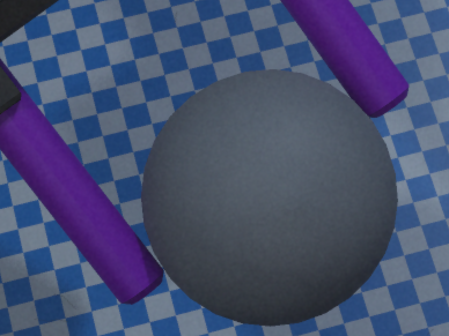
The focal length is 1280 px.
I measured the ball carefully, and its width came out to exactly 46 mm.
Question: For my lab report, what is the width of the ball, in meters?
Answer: 0.046 m

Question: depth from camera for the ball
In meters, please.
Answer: 0.216 m

